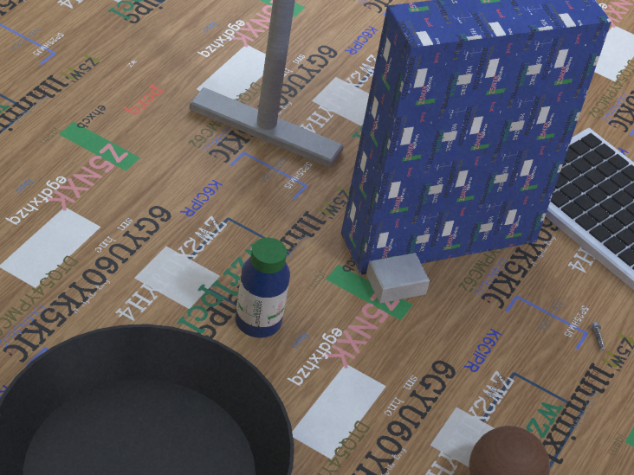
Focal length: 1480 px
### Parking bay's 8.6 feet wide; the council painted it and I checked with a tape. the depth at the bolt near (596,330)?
4.5 feet

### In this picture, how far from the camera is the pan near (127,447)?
4 feet

